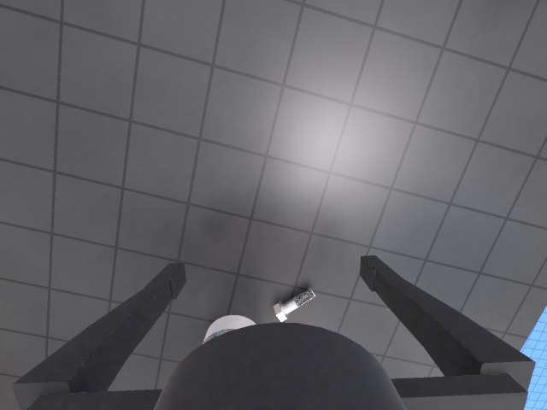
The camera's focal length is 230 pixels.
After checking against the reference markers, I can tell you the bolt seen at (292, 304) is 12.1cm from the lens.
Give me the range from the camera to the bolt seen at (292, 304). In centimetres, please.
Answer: 12.1cm
